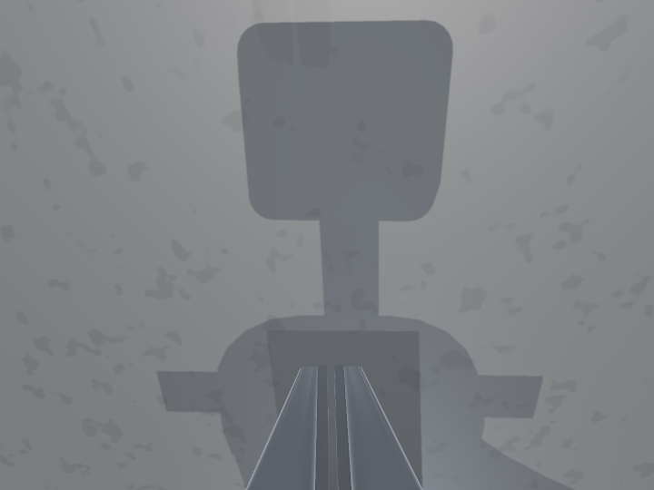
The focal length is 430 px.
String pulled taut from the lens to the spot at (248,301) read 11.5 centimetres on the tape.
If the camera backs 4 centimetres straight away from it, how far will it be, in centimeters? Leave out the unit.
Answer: 15.5
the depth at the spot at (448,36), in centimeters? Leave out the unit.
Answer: 8.5
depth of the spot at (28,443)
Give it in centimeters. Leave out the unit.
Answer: 14.6
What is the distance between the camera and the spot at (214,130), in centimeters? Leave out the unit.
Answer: 9.5
